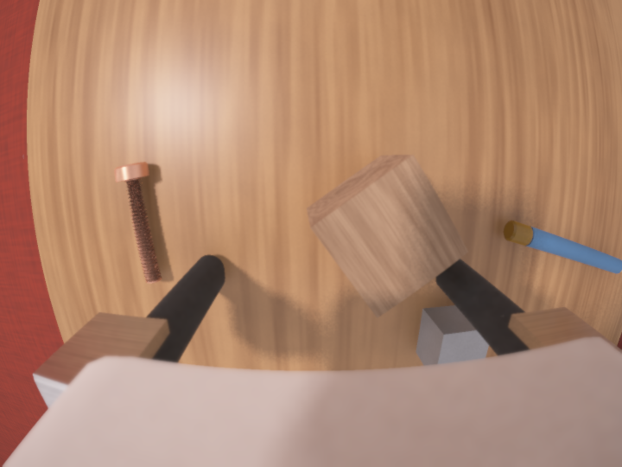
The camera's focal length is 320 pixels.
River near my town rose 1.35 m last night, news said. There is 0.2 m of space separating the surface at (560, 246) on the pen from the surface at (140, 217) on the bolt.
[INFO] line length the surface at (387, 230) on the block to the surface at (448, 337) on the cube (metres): 0.06
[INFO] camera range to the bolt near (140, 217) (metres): 0.12
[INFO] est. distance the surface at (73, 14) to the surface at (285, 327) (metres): 0.19
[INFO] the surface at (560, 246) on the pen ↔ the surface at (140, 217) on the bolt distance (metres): 0.2
